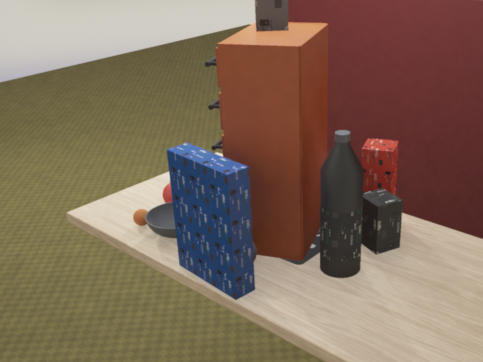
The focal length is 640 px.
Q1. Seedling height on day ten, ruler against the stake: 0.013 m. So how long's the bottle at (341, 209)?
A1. 0.32 m.

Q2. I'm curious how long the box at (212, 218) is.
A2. 0.29 m.

